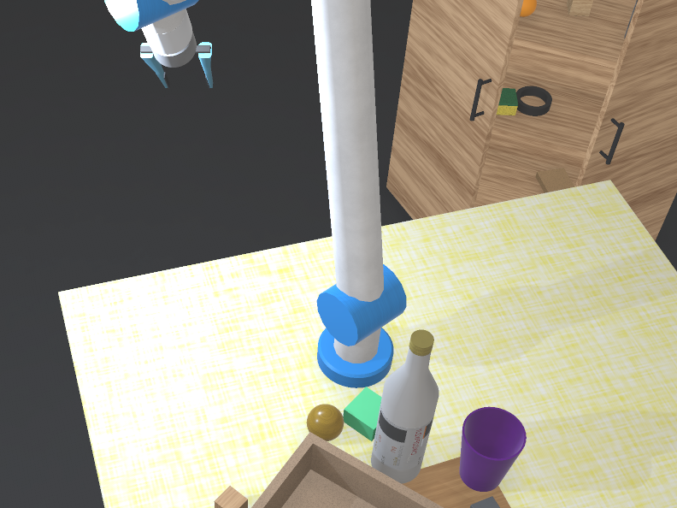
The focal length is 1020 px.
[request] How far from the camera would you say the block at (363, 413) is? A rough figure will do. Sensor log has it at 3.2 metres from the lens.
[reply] 3.2 metres.
